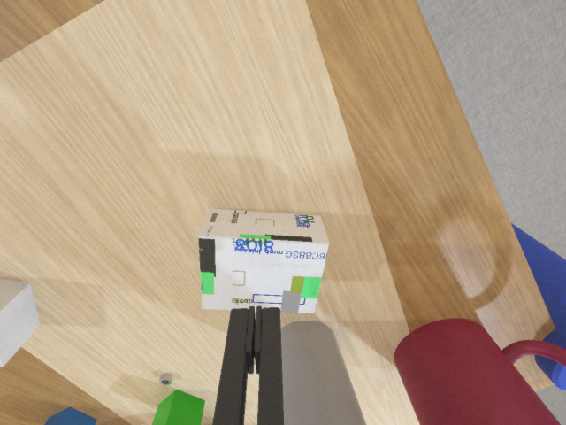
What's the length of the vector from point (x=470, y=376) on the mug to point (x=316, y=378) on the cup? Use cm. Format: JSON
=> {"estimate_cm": 10.4}
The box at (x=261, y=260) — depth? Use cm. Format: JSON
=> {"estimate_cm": 14.9}
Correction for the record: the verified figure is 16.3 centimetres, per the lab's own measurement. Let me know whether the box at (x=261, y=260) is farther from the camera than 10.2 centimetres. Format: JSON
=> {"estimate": true}
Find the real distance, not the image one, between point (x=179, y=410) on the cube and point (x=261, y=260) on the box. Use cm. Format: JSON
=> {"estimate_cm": 20.9}
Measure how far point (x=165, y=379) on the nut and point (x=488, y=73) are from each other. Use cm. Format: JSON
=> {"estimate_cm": 137.7}
